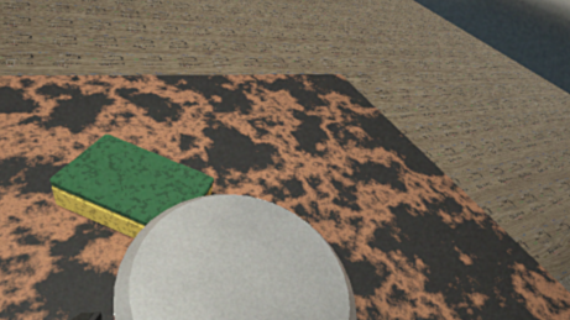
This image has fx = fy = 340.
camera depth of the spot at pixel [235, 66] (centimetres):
224.9
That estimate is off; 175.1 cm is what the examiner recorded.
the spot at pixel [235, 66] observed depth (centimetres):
175.1
